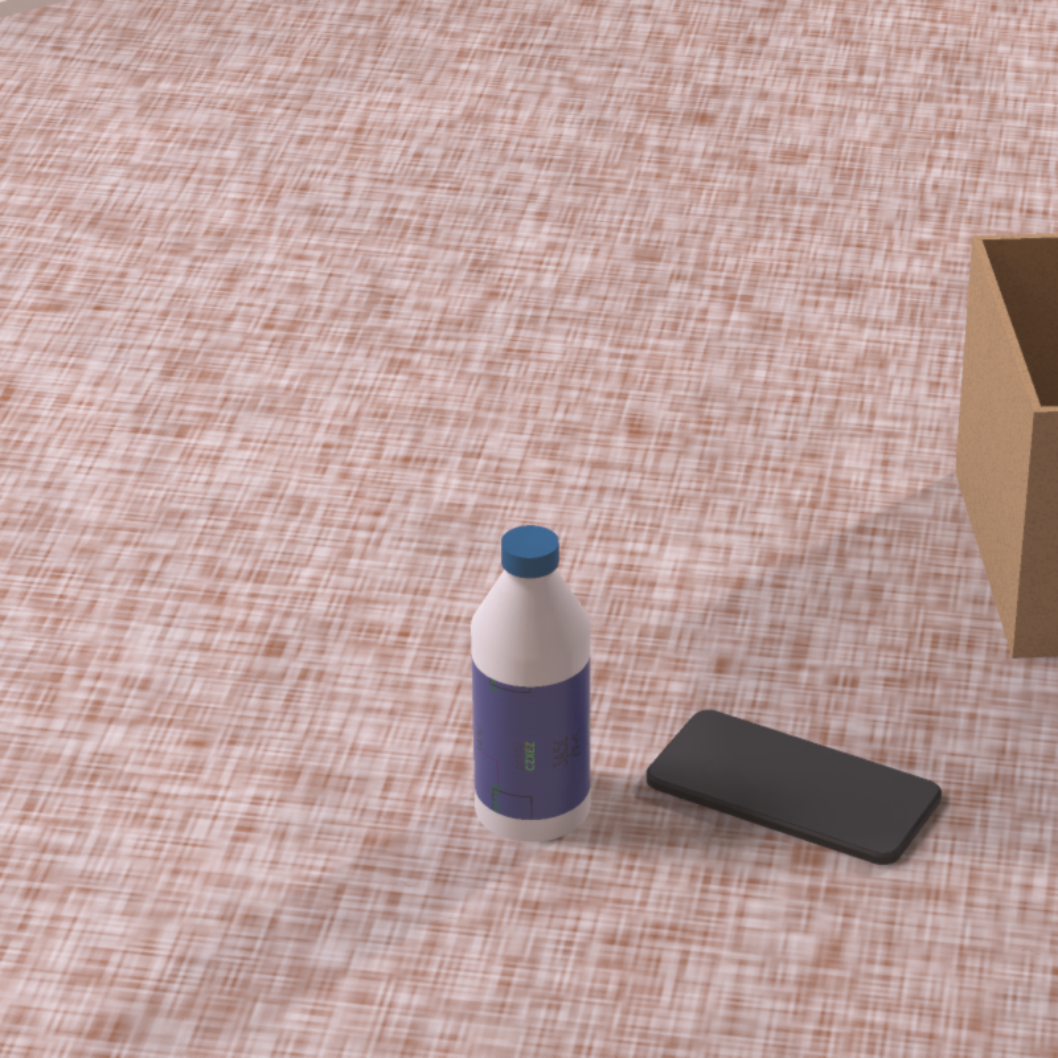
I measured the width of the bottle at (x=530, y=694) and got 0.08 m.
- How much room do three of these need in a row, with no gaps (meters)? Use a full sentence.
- Going by the figure you gave, it's 0.24 m.
